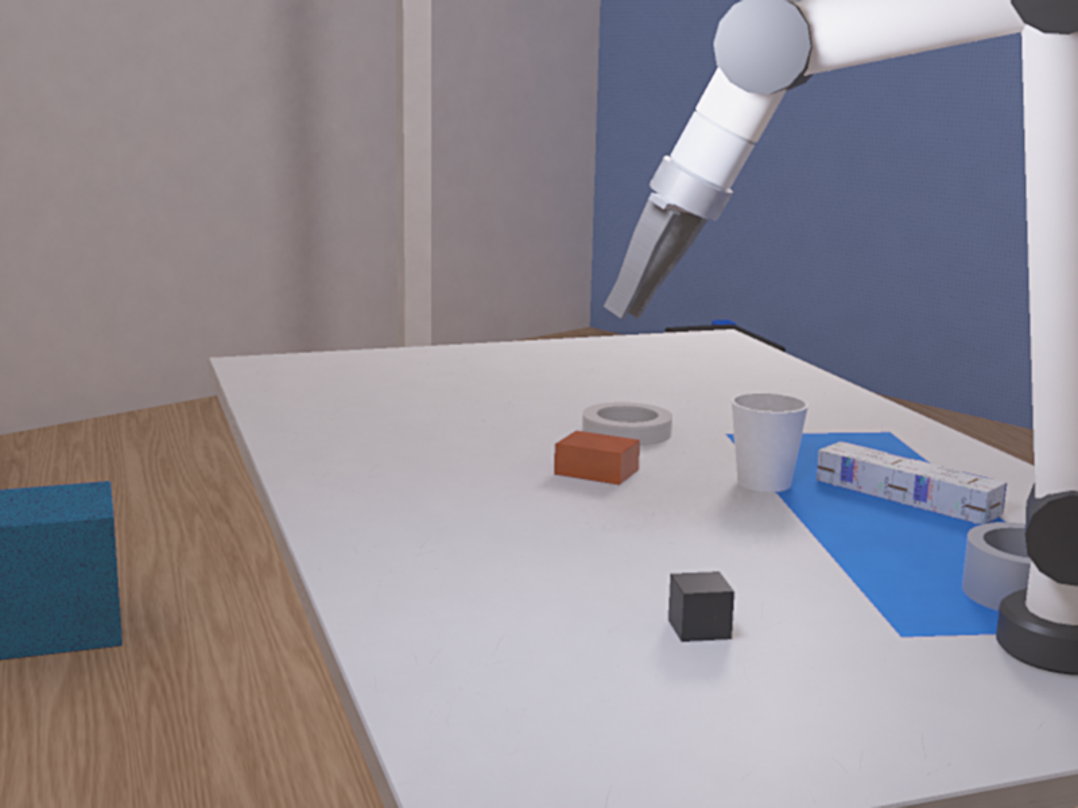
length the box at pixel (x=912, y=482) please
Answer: about 7.9 inches
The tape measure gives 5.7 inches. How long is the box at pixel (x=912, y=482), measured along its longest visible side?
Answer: 5.7 inches
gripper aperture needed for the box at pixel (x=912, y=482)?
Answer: about 1.4 inches
